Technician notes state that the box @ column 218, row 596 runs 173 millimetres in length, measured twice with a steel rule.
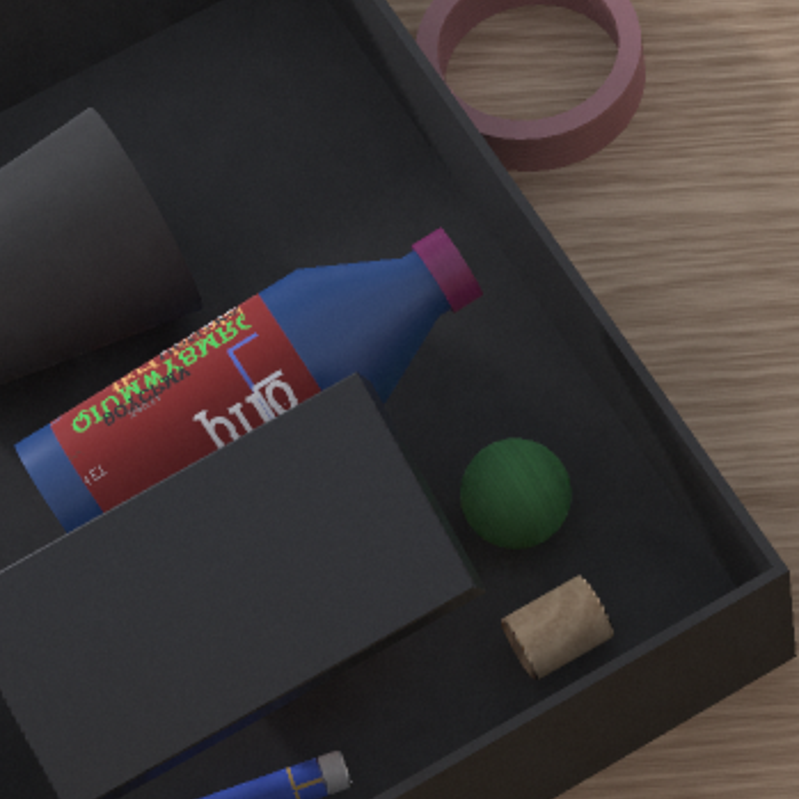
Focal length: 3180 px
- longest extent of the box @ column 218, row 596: 173 millimetres.
